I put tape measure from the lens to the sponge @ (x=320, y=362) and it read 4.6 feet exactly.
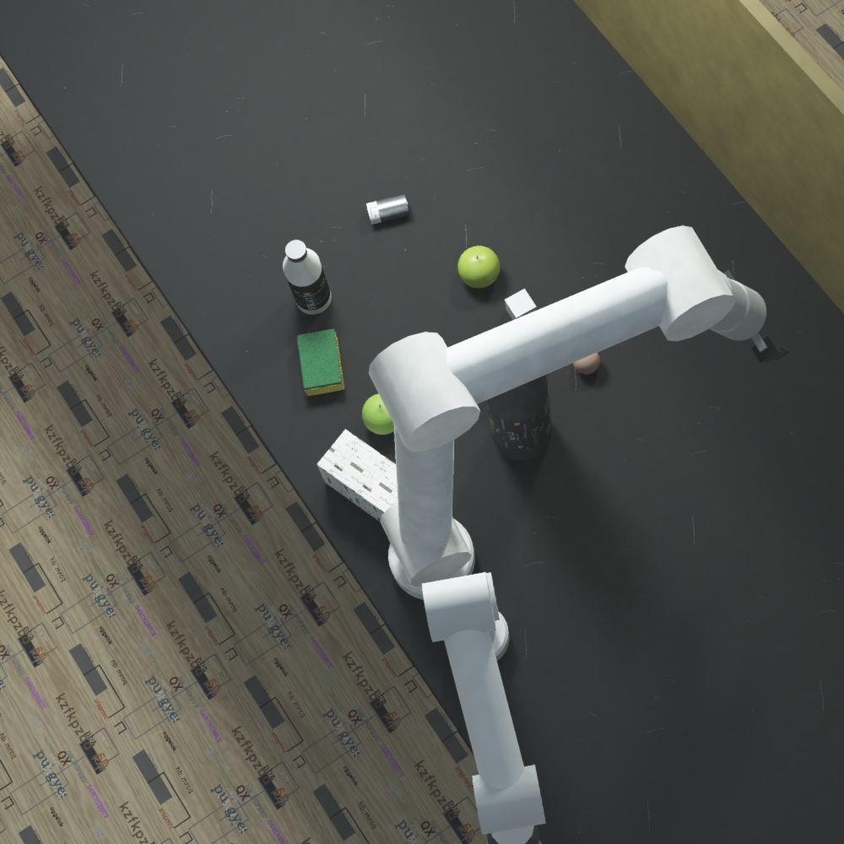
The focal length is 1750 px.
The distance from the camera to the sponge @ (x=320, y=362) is 4.6 feet.
